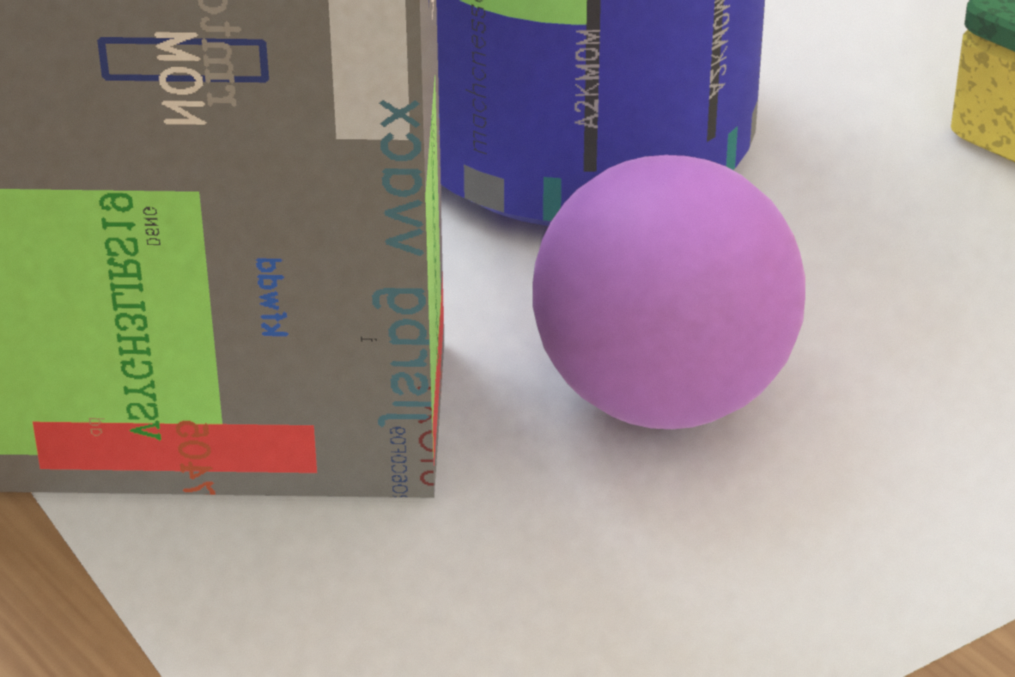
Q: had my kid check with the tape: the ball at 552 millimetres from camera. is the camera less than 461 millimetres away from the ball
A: no
